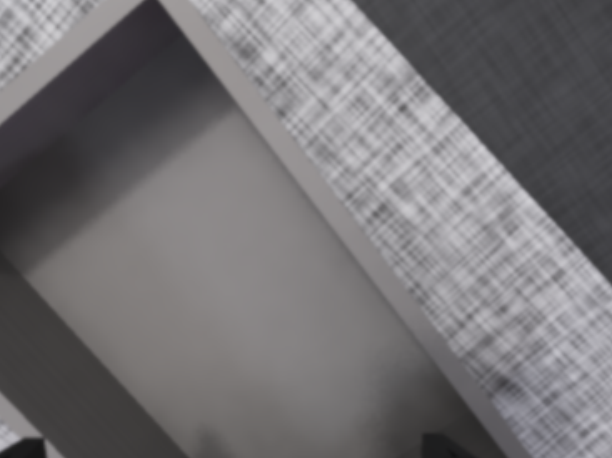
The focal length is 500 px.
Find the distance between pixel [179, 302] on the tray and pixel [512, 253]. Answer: around 111 mm
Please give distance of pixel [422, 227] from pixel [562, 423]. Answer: around 90 mm
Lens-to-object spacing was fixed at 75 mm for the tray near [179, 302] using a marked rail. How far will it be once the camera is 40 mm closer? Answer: 35 mm
